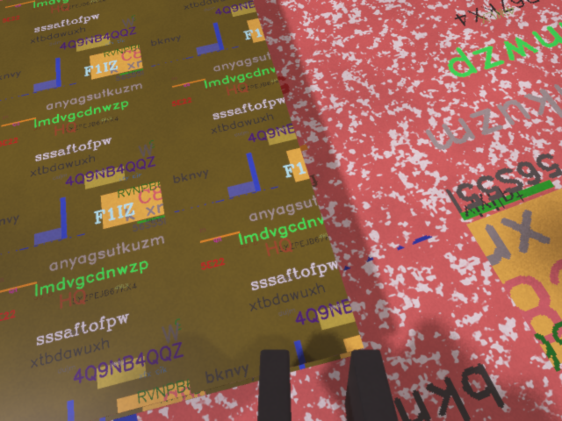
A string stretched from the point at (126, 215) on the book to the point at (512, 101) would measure 15.7 centimeters.
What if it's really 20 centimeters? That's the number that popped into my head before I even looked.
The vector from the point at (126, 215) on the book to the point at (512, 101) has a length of 15.7 centimeters.
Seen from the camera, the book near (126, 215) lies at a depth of 13.8 centimeters.
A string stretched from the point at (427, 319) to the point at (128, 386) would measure 9.5 centimeters.
